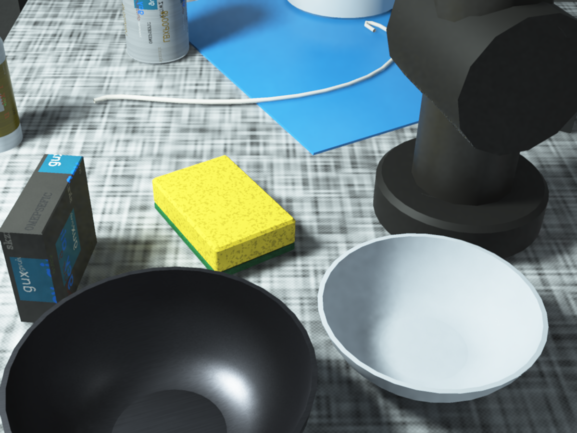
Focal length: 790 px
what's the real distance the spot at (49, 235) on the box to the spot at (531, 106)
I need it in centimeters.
Roughly 32.1 centimeters
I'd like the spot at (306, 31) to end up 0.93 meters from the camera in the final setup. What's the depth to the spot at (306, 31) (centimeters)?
Roughly 89.9 centimeters
